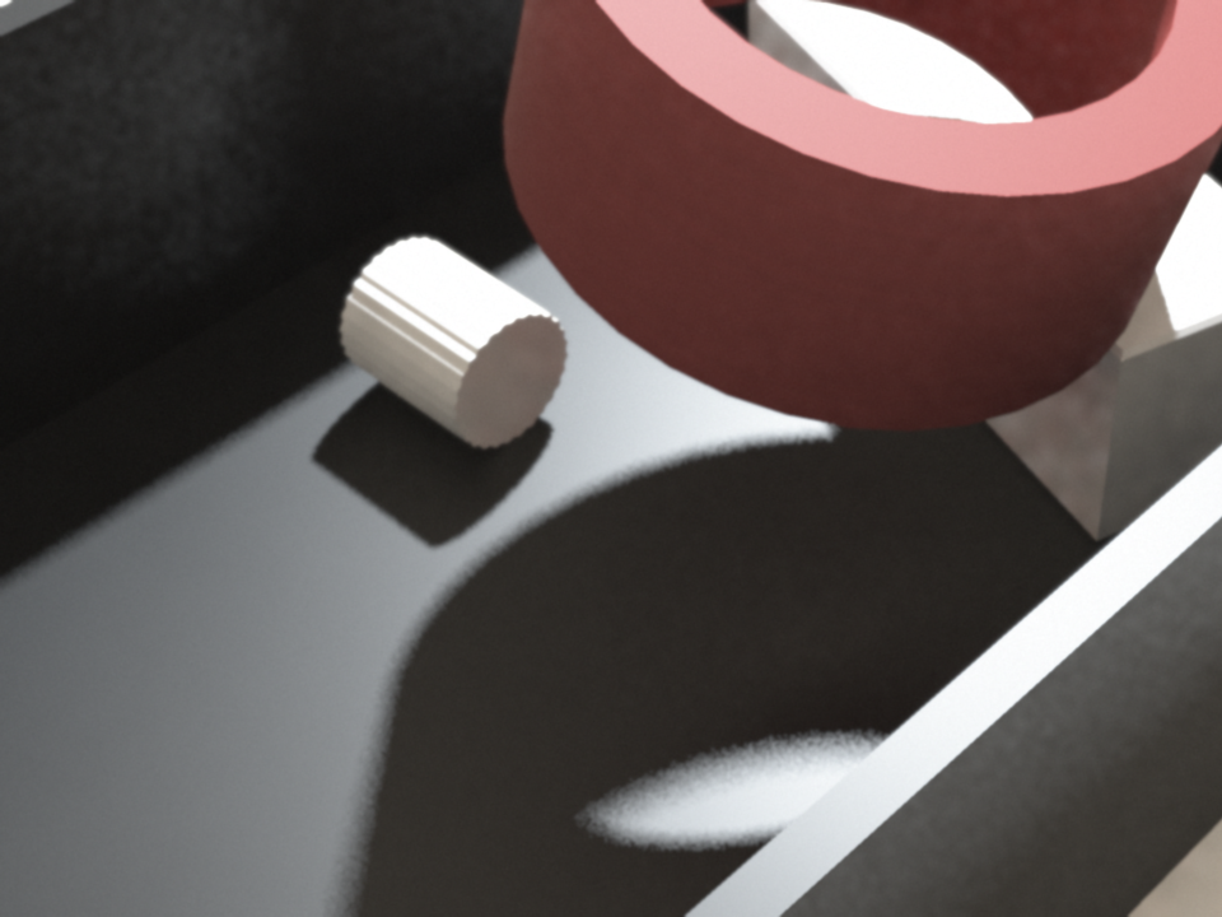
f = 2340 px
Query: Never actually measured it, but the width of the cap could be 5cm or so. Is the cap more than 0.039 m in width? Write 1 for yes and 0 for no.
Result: 0
